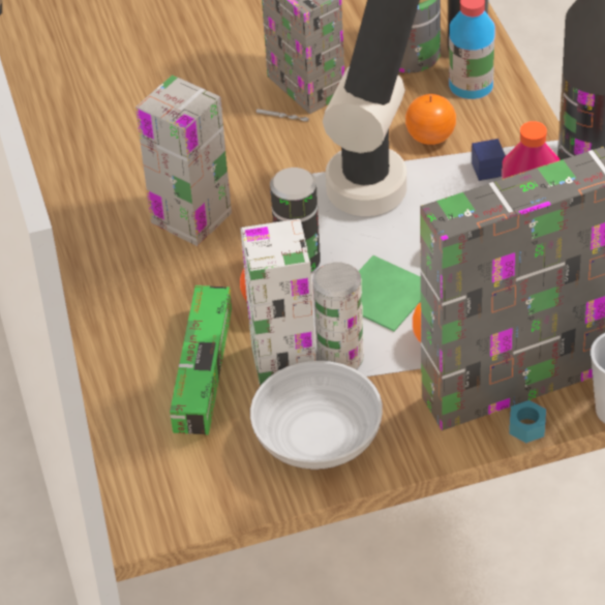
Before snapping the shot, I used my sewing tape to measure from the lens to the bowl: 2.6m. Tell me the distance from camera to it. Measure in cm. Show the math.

Distance = 260.0 cm (as stated)
Answer: 260.0 cm
